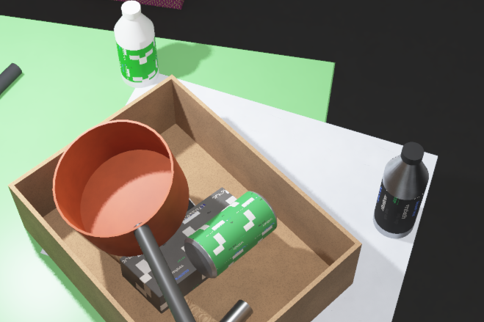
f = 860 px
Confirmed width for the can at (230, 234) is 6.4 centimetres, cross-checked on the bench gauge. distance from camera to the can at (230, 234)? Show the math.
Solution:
Physical span ≈ 6.4 cm (from the question)
Endpoints: (216, 215), (245, 252)
Apparent span = sqrt((245 - 216)^2 + (252 - 215)^2) = 47 px
Distance = focal length * physical span / apparent span = 860 * 6.4 / 47 = 117.1 cm
